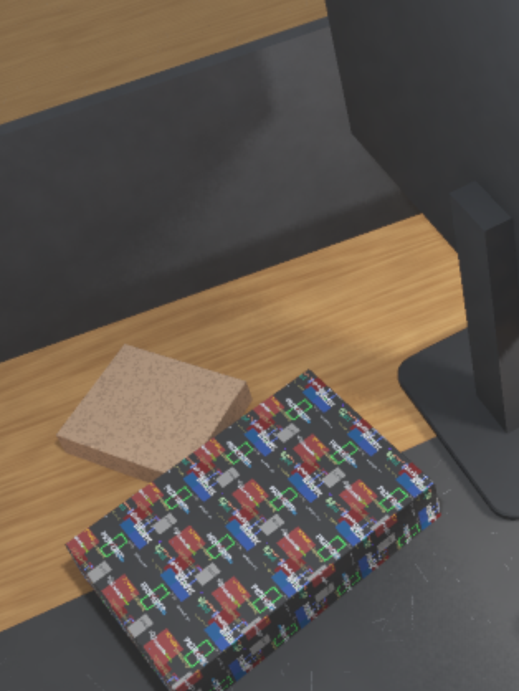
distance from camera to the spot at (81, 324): 1532 millimetres
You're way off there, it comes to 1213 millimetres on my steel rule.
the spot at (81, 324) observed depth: 1213 millimetres
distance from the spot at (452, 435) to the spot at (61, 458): 313 millimetres
